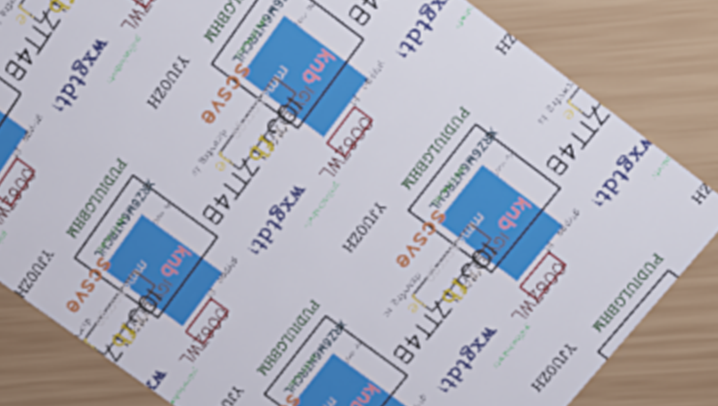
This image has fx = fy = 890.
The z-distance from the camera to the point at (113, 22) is 36 centimeters.
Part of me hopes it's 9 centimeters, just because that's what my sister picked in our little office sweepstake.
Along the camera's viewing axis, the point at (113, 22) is 36 centimeters out.
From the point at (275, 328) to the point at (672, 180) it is 17 centimeters.
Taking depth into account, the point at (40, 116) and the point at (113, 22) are 5 centimeters apart.
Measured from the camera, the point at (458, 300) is 38 centimeters away.
